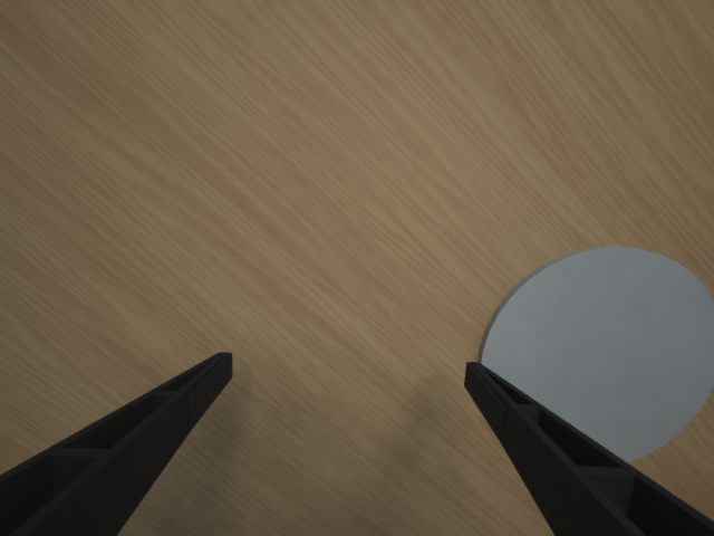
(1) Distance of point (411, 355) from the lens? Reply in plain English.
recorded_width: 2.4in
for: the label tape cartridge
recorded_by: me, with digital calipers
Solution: I'd say 5.6in.
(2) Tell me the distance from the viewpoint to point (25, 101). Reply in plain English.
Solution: Point (25, 101) sits about 4.8in away.
